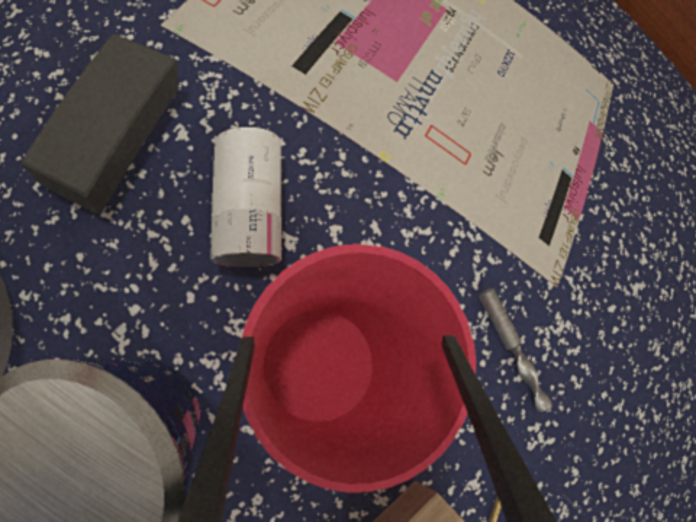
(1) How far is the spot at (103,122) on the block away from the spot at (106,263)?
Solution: 0.069 m.
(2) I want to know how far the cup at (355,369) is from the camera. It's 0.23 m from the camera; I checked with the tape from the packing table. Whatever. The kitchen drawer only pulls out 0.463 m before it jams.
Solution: 0.23 m.
